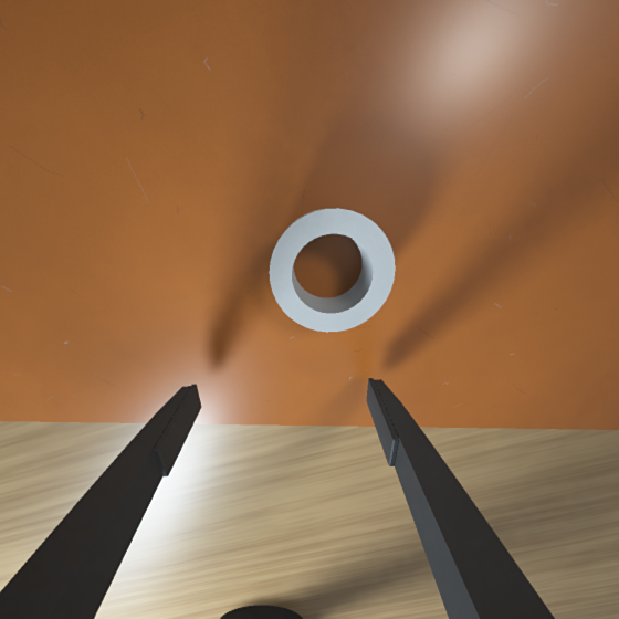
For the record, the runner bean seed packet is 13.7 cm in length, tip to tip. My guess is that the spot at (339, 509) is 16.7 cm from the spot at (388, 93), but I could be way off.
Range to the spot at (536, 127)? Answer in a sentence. It's 9.6 cm away.
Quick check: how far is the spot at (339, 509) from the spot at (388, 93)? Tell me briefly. Estimated: 24.8 cm.
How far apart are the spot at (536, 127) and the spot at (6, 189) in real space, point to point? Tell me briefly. Roughly 21.2 cm.
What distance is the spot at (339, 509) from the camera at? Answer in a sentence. The camera is 18.5 cm from the spot at (339, 509).
